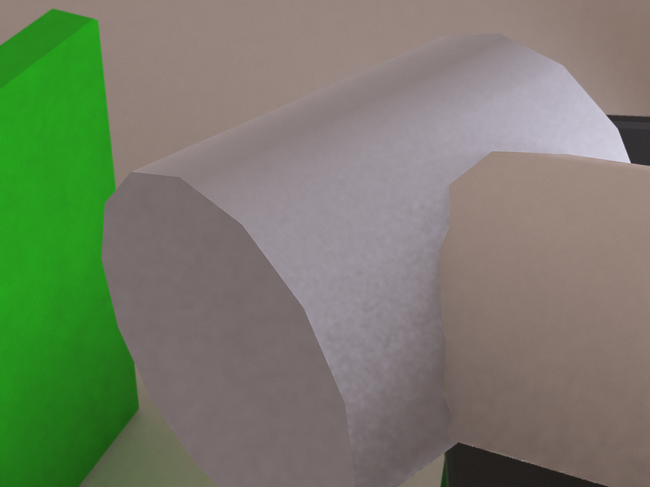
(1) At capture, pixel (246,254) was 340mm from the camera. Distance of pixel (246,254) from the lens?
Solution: 340mm
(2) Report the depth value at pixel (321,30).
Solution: 4166mm
